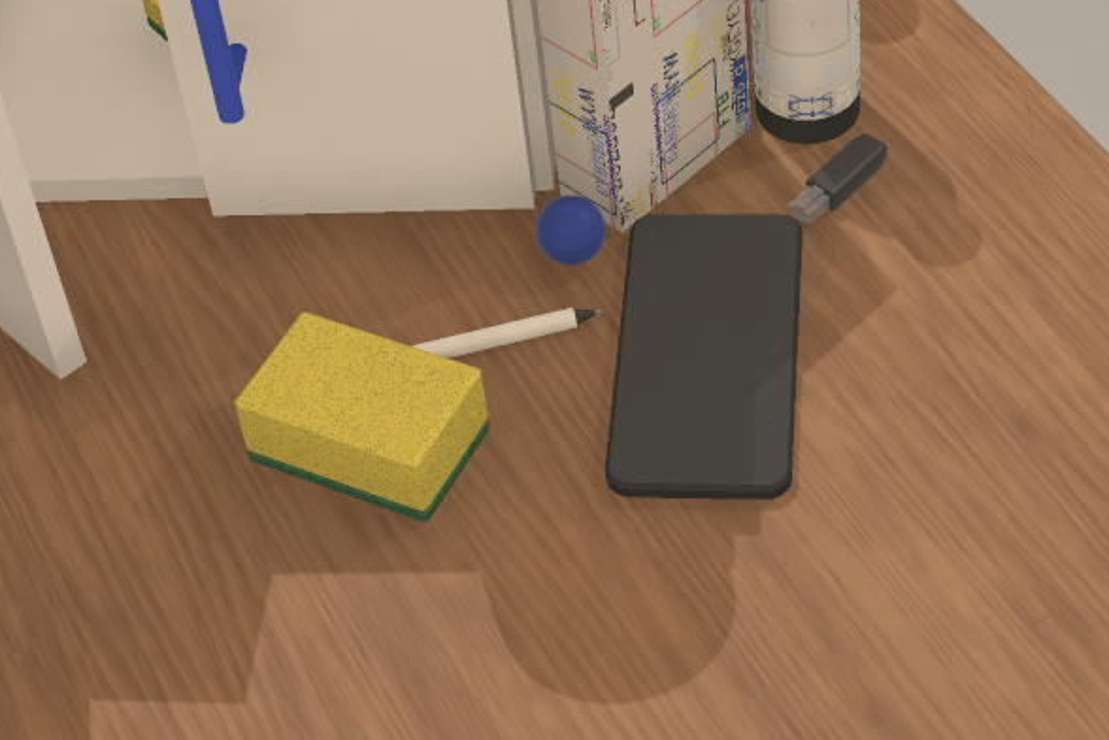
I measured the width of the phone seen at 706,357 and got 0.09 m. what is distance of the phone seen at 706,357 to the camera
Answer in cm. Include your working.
Actual size ≈ 9.0 cm (your figure)
Edge pixels: (618, 352), (797, 360)
Size in the image = √((797 − 618)² + (360 − 352)²) = 179 px
Focal length ≈ 2630 px
Distance = focal length × actual size ÷ size in the image = 2630 × 9.0 ÷ 179 = 132.2 cm
